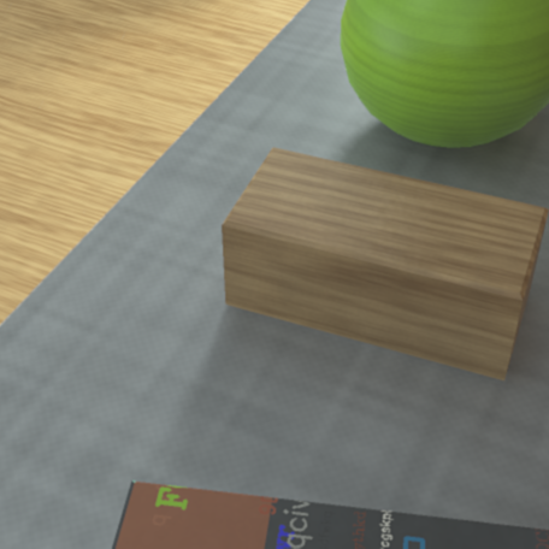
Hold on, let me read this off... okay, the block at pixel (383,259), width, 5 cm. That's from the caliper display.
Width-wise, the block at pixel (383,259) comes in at 5 cm.
